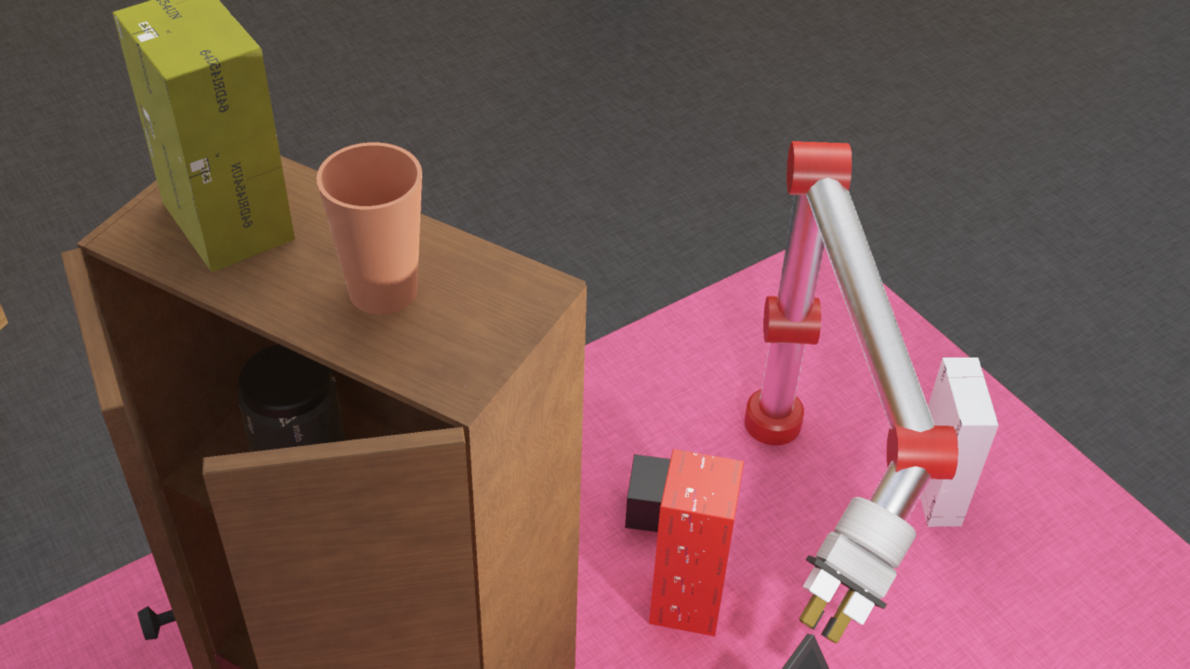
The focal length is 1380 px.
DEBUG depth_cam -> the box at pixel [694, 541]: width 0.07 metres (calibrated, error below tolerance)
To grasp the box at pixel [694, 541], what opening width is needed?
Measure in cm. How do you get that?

Real span ≈ 7.0 cm (given)
There's nothing to calculate: the width is 7.0 cm.
